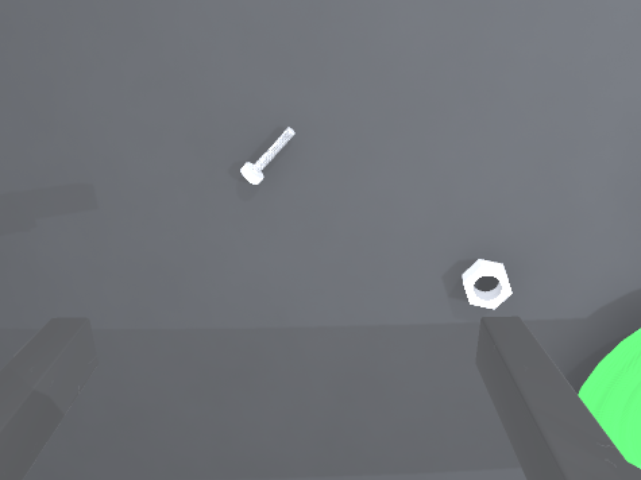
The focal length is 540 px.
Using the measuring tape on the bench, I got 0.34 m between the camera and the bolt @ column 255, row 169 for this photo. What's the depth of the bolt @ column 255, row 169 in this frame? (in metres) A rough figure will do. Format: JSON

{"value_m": 0.34}

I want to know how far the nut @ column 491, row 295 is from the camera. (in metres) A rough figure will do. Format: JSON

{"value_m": 0.34}

